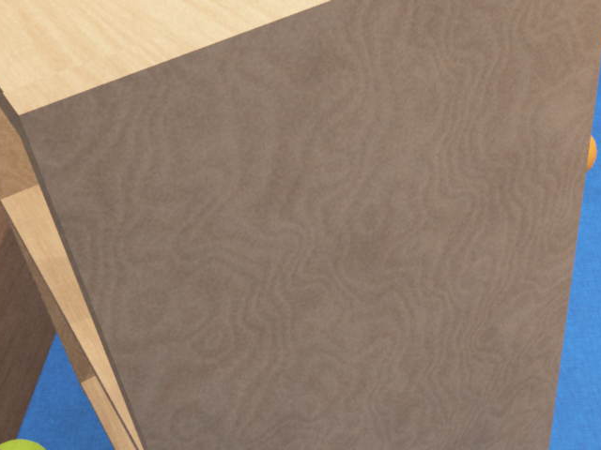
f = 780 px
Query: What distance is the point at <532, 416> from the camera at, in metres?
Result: 0.489 meters
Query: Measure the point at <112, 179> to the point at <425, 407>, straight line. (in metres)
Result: 0.239 meters
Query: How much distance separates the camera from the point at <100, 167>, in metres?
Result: 0.241 meters
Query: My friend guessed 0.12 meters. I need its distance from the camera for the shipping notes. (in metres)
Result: 0.241 meters
